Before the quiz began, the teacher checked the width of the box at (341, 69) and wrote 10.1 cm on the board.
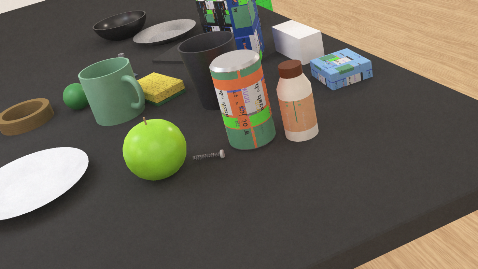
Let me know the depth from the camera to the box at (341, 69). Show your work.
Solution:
True span ≈ 10.1 cm (from the question)
Opposite edges: (315, 77), (368, 59)
Span in pixels = √((368 - 315)² + (77 - 59)²) = 56 px
Focal length ≈ 500 px
Depth = focal length × true span / span in pixels = 500 × 10.1 / 56 = 90.2 cm
